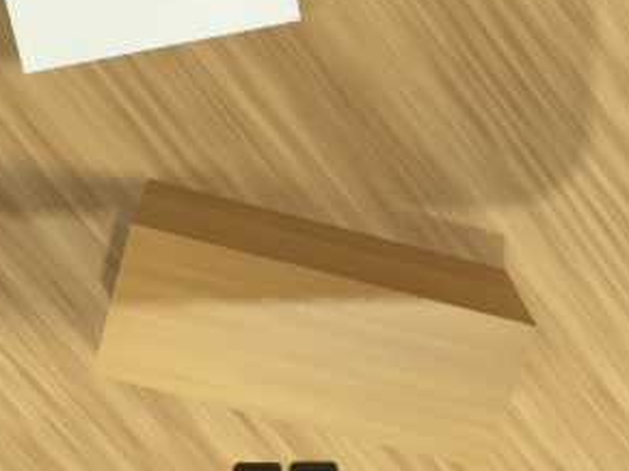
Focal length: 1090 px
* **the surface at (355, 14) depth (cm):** 21.9
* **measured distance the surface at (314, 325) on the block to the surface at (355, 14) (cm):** 6.3
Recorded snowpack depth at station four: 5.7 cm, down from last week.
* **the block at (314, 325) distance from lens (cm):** 20.9
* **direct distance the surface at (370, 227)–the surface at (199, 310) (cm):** 4.6
